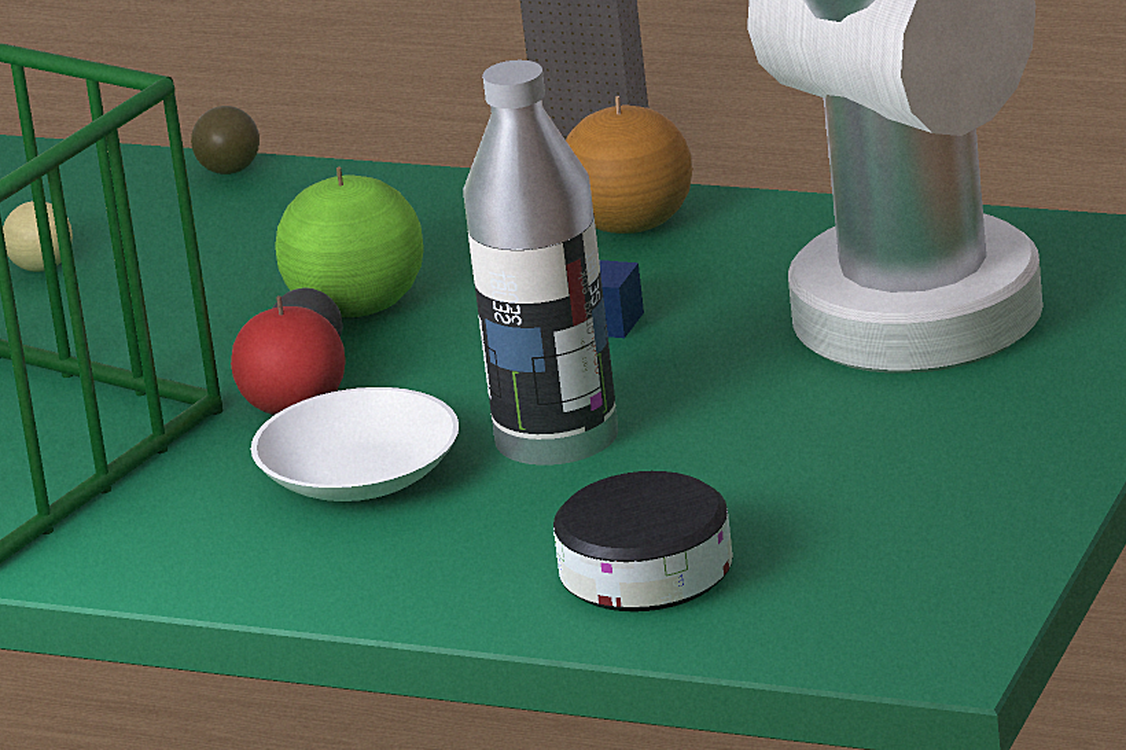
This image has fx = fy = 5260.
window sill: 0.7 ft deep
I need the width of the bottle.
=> 0.2 ft.
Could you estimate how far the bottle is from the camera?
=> 8.7 ft.
